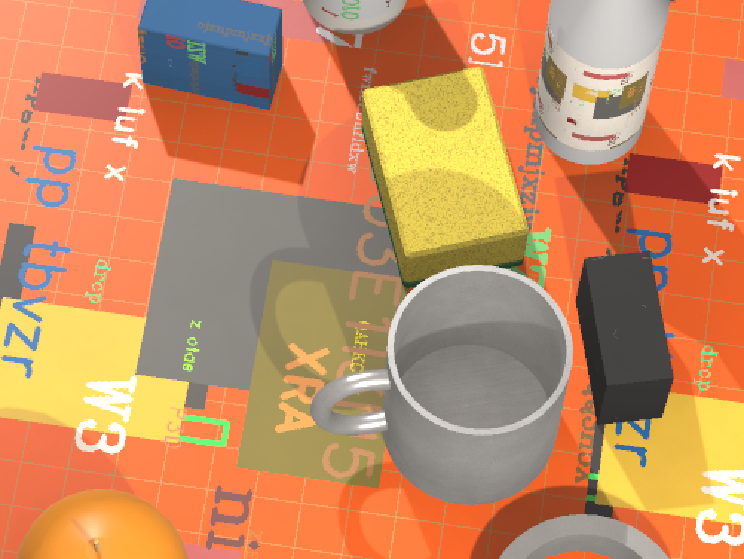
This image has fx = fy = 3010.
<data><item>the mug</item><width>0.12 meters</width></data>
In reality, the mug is 0.12 meters wide.
